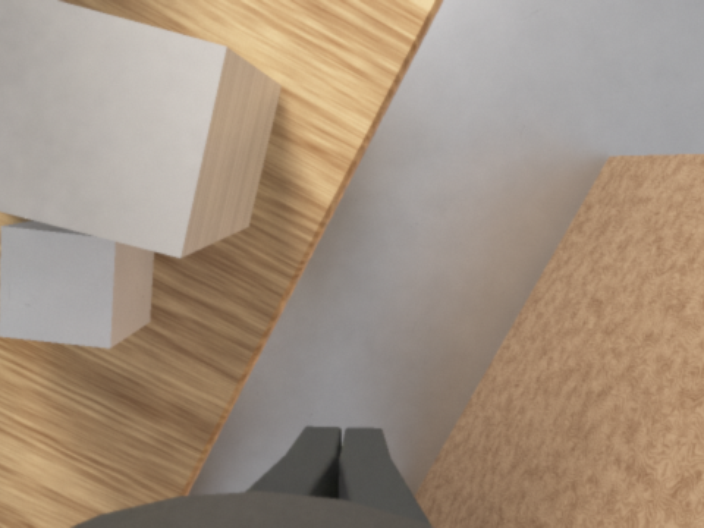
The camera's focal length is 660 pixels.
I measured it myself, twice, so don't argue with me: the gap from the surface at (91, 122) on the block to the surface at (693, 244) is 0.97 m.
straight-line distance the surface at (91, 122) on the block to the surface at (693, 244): 0.97 m
